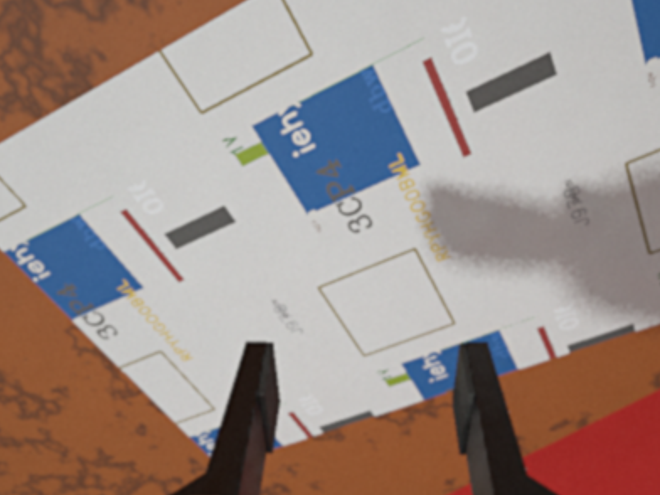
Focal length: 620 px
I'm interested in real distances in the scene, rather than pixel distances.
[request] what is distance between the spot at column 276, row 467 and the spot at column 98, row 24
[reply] 254 mm
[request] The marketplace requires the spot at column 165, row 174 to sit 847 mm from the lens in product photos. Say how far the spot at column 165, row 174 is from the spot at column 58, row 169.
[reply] 44 mm
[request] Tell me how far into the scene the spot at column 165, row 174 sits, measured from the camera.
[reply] 261 mm
